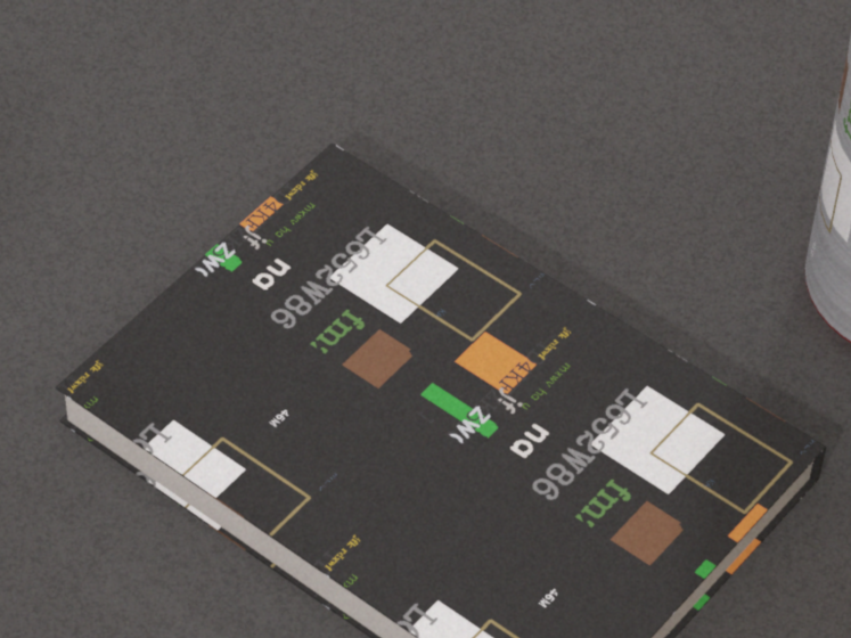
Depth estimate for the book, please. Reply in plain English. Measured from the camera, the book is 82.7 centimetres away.
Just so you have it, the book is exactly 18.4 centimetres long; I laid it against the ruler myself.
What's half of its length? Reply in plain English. It works out to 9.2 centimetres.
